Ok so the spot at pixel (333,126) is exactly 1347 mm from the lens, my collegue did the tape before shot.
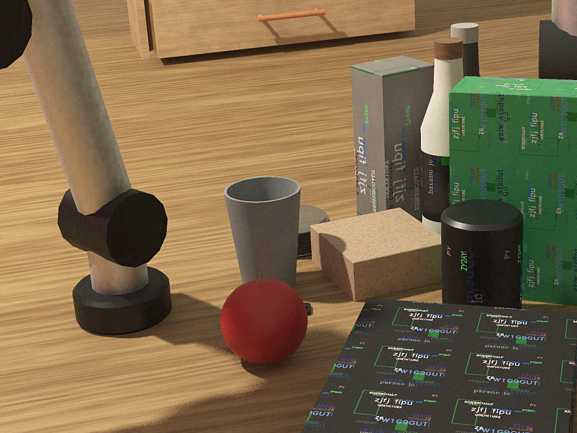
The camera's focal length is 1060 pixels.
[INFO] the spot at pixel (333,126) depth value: 1347 mm
